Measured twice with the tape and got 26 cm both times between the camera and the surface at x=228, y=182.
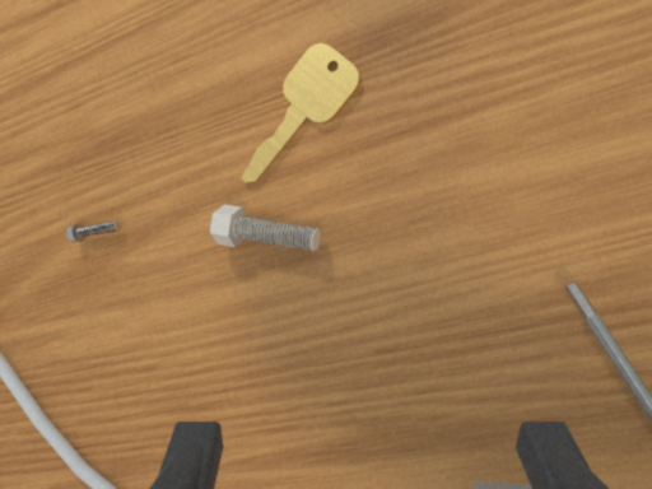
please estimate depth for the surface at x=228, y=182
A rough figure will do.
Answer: 26 cm
